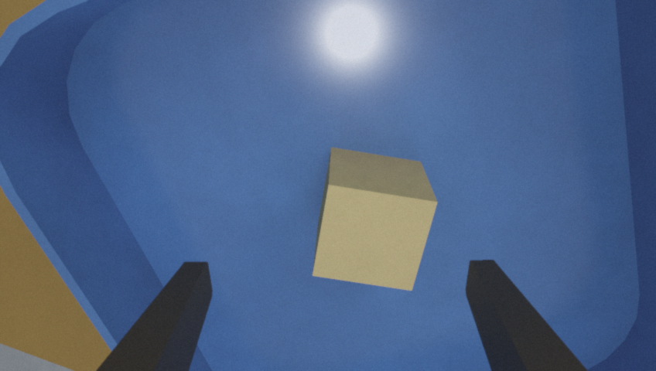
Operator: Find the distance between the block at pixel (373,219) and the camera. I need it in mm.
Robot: 198 mm
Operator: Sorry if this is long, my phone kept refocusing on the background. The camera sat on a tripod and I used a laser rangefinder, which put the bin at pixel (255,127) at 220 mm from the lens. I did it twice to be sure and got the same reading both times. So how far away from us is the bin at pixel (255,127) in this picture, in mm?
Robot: 220 mm
